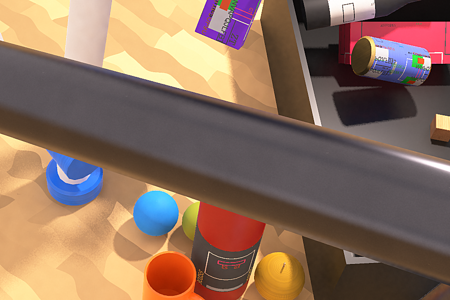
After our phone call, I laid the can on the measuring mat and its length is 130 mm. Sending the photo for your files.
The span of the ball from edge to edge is 63 mm.
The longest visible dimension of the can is 130 mm.
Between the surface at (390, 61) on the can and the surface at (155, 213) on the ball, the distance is 448 mm.
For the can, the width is 63 mm.
